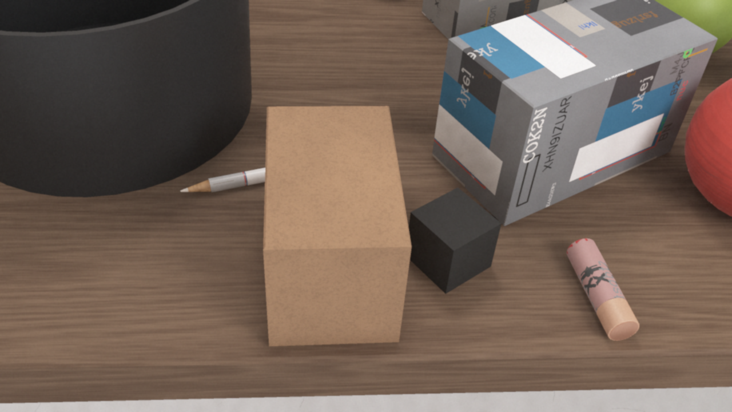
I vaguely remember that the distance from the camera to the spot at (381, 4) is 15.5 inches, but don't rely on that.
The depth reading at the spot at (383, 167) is 12.8 inches.
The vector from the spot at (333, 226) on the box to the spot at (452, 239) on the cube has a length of 2.7 inches.
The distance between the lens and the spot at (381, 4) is 21.5 inches.
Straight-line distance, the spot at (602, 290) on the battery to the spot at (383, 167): 4.5 inches.
